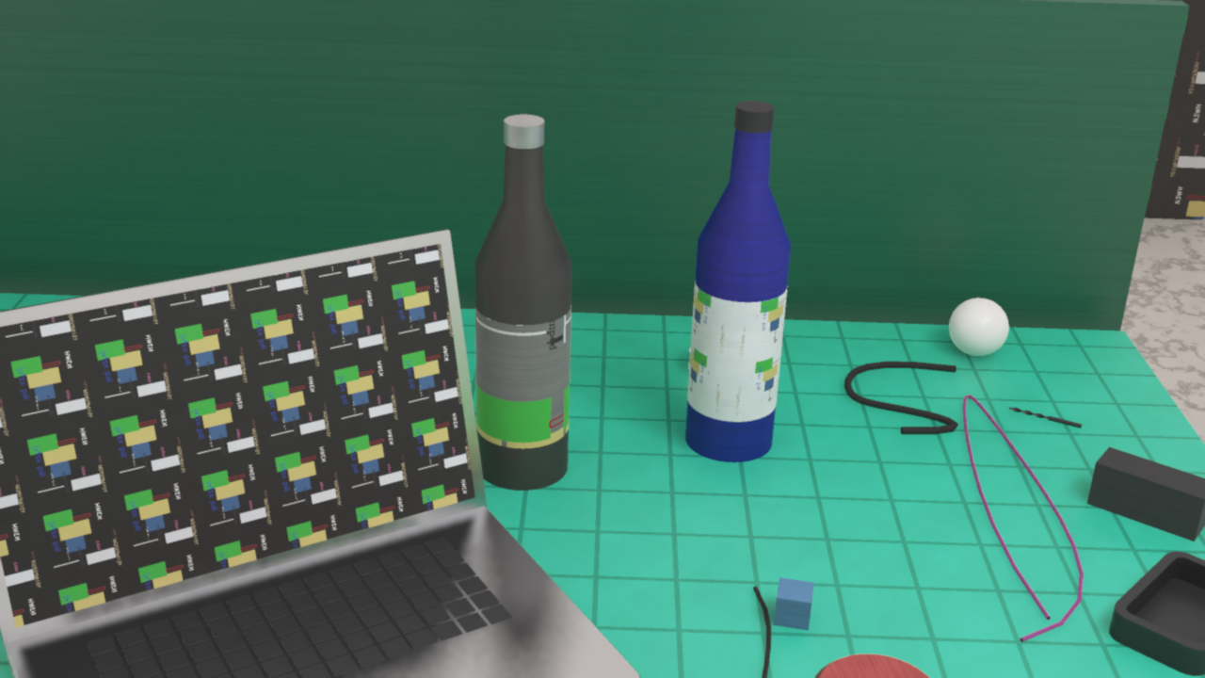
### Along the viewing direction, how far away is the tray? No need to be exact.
roughly 103 cm

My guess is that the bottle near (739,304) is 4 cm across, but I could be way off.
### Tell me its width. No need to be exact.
roughly 7 cm

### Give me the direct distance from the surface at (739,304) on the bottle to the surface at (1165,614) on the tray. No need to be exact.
roughly 39 cm

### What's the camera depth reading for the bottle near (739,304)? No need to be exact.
roughly 115 cm

